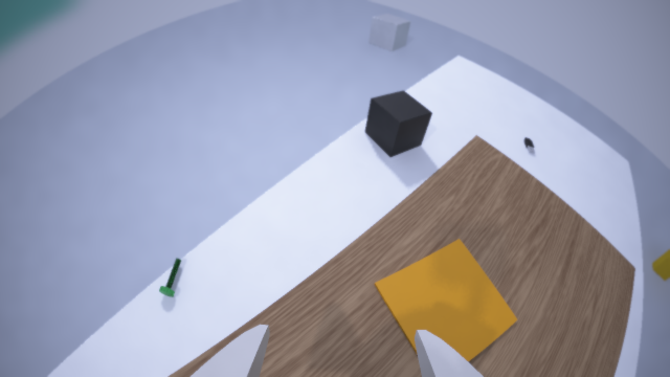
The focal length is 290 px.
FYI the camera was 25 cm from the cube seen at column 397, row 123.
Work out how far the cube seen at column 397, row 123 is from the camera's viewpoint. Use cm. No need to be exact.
25 cm
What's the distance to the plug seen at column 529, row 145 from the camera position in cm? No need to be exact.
31 cm
